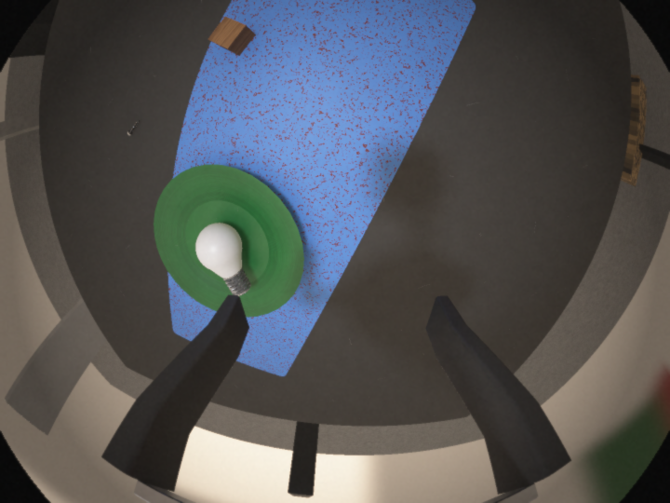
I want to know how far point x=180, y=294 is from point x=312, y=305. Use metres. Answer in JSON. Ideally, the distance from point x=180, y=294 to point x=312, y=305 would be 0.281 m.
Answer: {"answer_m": 0.206}
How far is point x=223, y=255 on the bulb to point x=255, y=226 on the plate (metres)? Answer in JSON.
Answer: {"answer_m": 0.05}
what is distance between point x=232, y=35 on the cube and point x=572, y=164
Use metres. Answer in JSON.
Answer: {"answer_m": 0.414}
